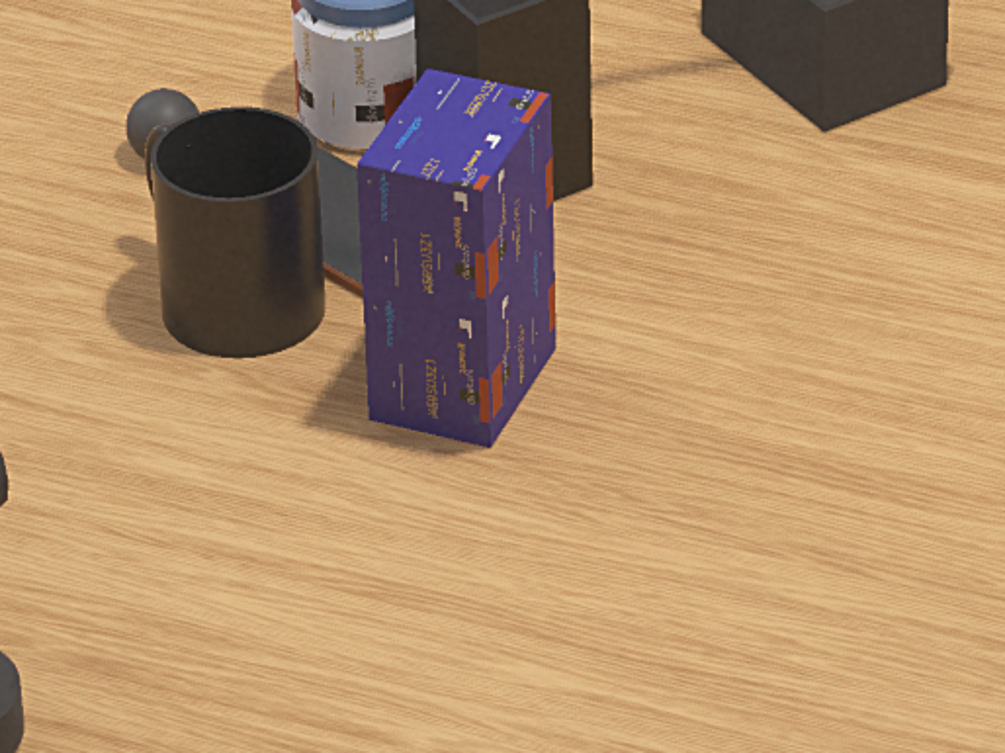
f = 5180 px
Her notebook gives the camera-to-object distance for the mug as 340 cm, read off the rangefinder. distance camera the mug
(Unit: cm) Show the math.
Depth = 340.0 cm, as given
There's nothing to calculate: the depth is 340.0 cm.
